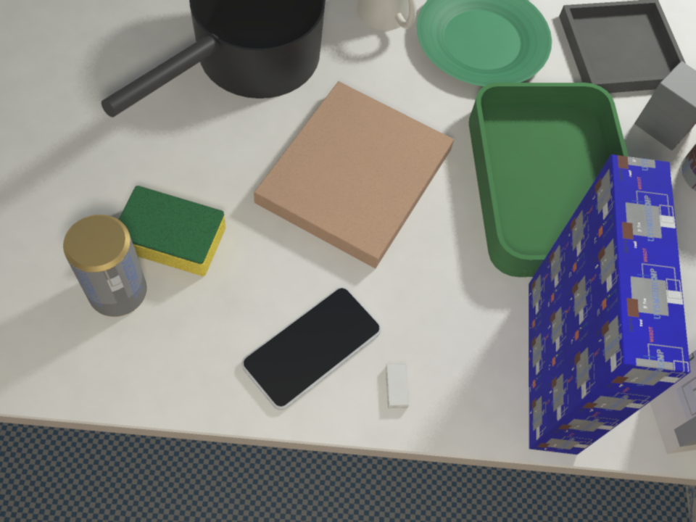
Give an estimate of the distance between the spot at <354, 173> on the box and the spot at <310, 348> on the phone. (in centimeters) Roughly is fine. About 23 centimeters apart.
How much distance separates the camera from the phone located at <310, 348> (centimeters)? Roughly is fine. I'd estimate 89 centimeters.
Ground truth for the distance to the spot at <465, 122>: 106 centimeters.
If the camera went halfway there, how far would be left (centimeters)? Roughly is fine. Going by the figure you gave, it's 53 centimeters.
